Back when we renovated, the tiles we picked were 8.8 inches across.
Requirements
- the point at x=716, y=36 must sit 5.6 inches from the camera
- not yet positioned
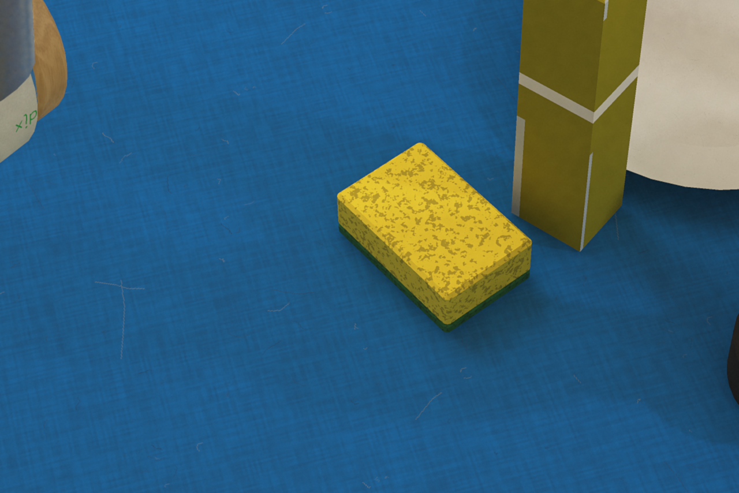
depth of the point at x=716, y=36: 44.9 inches
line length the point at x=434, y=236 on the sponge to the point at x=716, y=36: 9 inches
